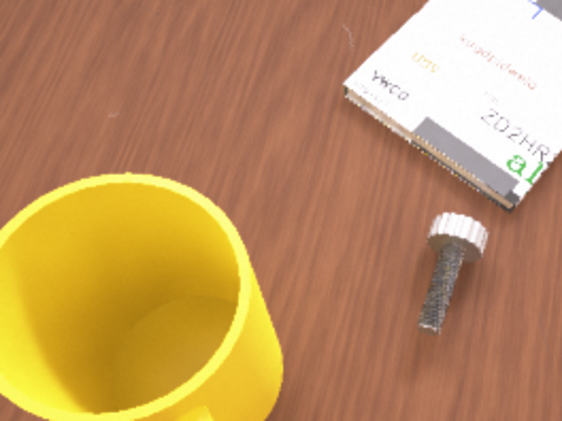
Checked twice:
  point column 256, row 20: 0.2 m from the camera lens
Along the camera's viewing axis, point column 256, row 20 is 0.2 m out.
